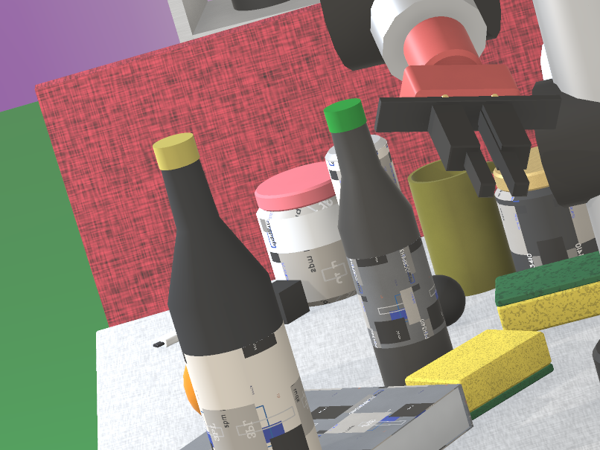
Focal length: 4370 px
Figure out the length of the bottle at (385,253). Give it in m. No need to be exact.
0.2 m
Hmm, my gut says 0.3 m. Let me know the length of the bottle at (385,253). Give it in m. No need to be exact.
0.2 m
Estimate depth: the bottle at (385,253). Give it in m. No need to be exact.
3.4 m
